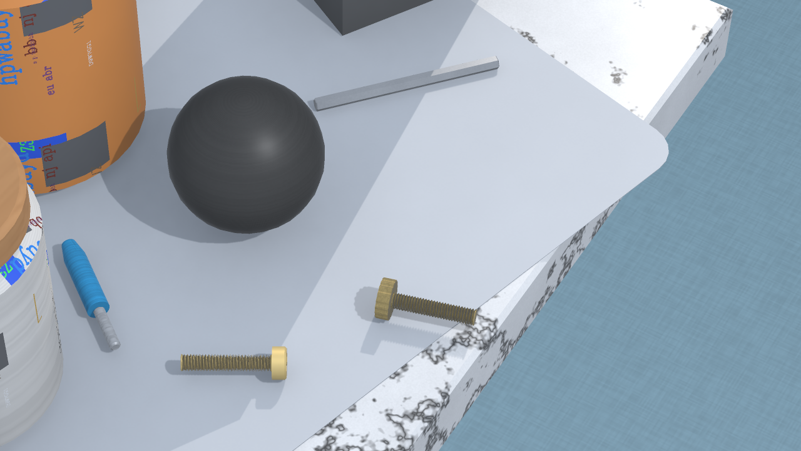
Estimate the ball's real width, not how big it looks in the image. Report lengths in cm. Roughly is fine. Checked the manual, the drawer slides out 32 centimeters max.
Around 5 centimeters across.
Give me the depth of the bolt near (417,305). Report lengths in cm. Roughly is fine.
Around 78 centimeters.
